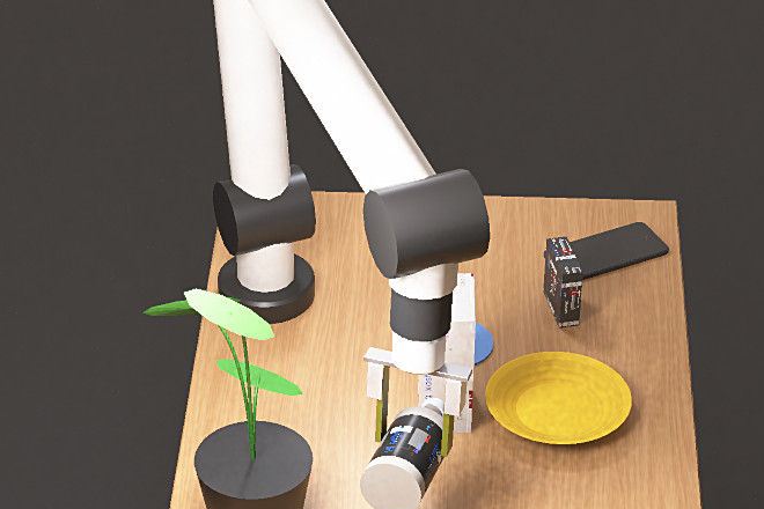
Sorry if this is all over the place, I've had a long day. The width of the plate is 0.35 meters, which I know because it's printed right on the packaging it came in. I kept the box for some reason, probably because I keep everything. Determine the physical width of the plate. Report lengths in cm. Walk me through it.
Physical span ~ 35.0 cm, as given
There's nothing to calculate: the width is 35.0 cm.
